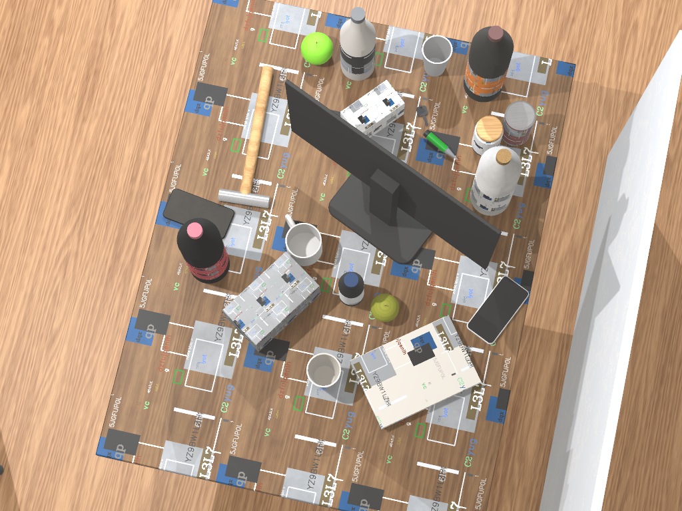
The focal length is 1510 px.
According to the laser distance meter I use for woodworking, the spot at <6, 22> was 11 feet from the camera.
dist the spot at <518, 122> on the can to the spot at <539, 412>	2.5 feet
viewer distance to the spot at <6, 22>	11 feet
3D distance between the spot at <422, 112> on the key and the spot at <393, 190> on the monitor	1 foot
